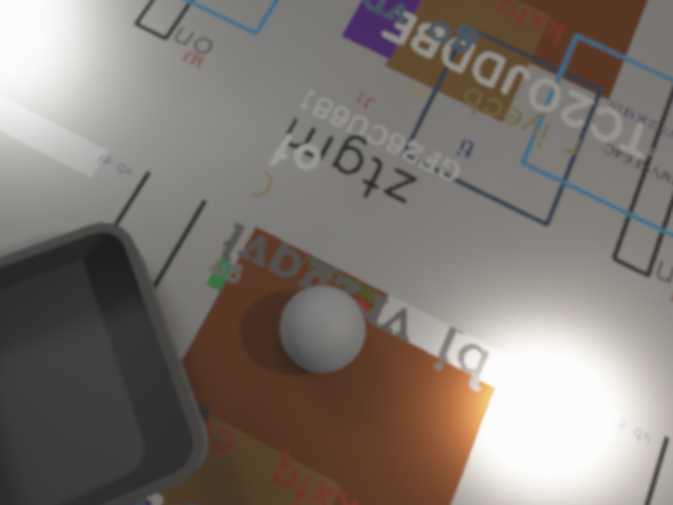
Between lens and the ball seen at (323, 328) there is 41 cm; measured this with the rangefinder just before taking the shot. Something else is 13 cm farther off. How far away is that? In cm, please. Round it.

54 cm

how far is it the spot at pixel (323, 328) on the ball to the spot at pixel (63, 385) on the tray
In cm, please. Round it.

about 17 cm

